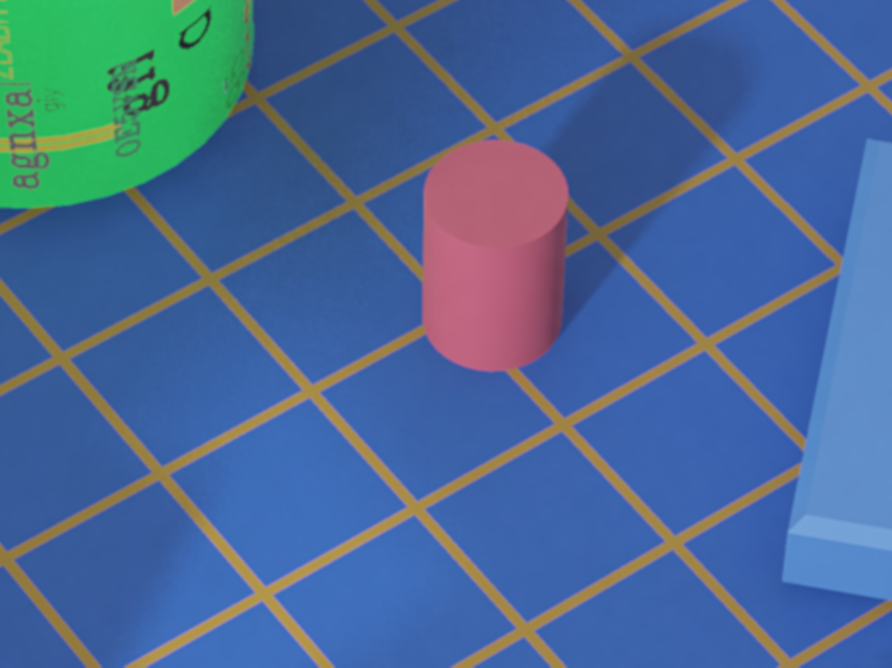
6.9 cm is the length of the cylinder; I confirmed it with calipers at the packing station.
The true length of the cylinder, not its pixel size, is 6.9 cm.
